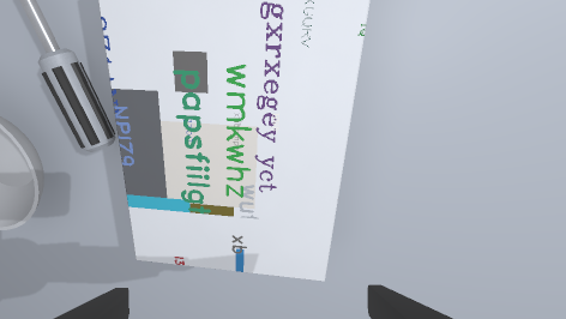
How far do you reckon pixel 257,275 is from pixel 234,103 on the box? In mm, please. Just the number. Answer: 165
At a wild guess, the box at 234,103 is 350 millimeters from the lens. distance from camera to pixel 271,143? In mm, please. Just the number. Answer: 185
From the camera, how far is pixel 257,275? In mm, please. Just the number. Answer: 274
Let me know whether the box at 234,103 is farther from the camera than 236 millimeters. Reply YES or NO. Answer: NO
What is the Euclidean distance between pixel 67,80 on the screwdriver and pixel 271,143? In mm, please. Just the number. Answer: 140
